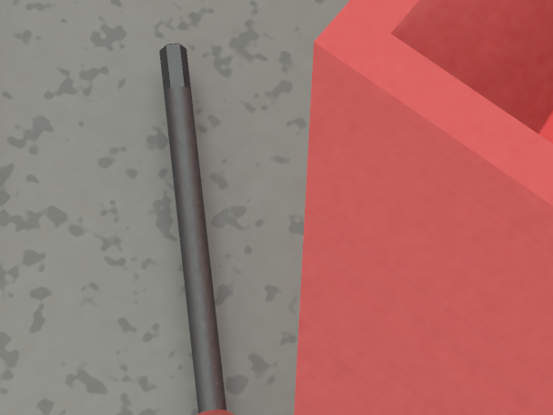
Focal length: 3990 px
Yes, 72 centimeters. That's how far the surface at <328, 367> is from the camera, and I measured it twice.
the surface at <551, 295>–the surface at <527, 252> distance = 1 centimeter.
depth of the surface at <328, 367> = 72 centimeters.
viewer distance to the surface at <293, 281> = 78 centimeters.
